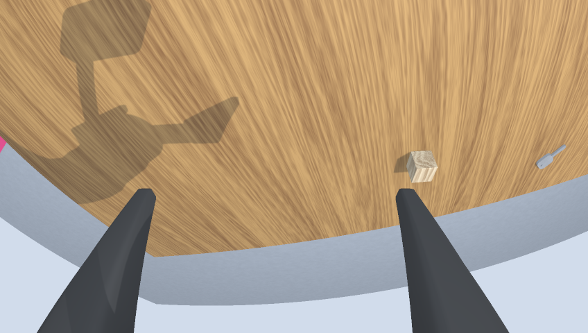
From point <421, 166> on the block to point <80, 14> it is 0.33 m.
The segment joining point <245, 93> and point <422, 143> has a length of 0.18 m.
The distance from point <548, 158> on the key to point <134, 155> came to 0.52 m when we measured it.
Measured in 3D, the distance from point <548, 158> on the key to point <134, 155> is 0.52 m.
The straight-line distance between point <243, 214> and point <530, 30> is 0.38 m.
